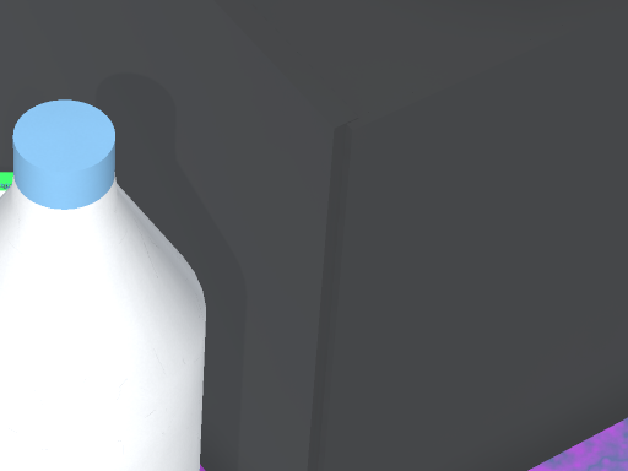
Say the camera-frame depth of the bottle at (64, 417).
Approx. 99.5 centimetres

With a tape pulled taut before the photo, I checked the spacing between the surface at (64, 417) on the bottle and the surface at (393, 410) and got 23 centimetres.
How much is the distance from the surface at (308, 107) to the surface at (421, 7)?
Approx. 6.1 centimetres

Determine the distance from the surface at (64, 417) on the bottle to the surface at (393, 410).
23 centimetres

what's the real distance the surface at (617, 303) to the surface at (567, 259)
Approx. 5.2 centimetres

